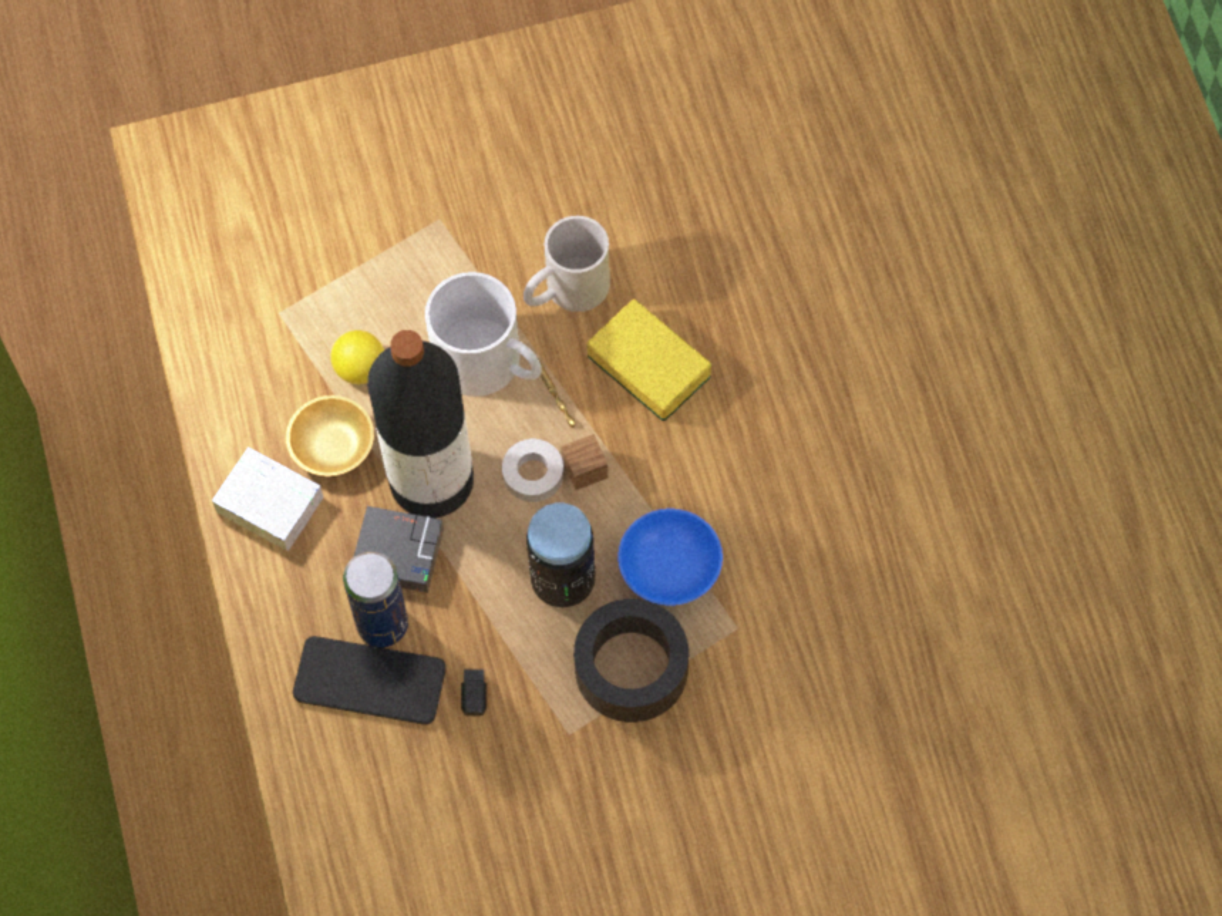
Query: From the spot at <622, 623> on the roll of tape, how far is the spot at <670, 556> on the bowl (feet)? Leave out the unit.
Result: 0.3
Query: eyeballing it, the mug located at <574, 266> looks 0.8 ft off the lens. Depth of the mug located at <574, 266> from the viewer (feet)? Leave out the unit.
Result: 9.3
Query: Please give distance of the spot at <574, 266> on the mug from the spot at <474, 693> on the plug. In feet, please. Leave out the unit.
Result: 1.6
